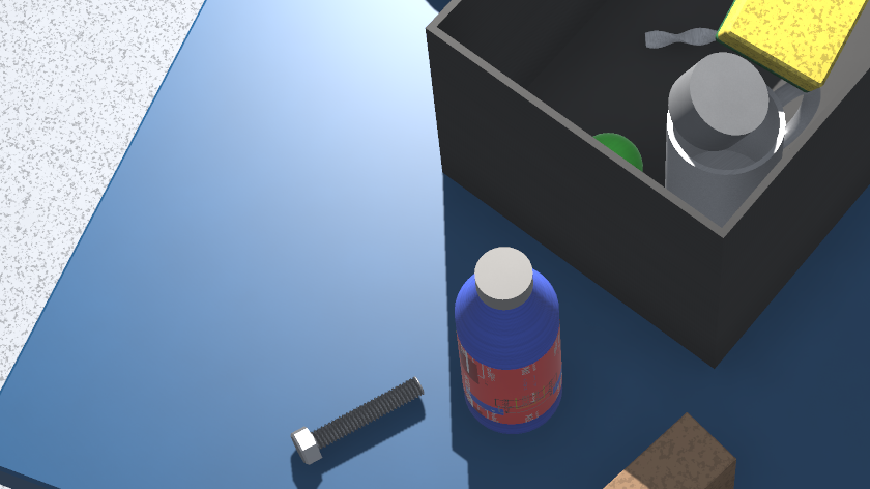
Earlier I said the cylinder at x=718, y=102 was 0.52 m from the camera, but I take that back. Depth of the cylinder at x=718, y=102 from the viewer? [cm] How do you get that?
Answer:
Actual size ≈ 5.5 cm
Edge pixels: (680, 133), (757, 70)
Size in the image = √((757 - 680)² + (133 - 70)²) = 99 px
Focal length ≈ 2950 px
Depth = focal length · actual size / size in the image = 2950 · 5.5 / 99 = 163.9 cm
